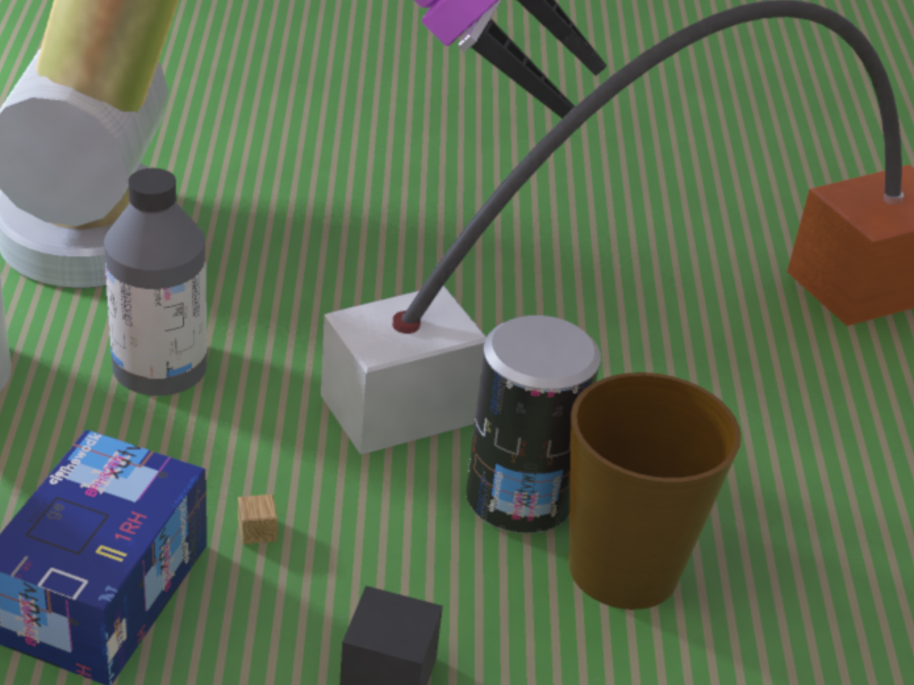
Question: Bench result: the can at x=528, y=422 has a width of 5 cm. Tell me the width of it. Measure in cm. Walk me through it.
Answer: Real span = 5.0 cm, as given
No estimate is needed, so the answer is 5.0 cm.
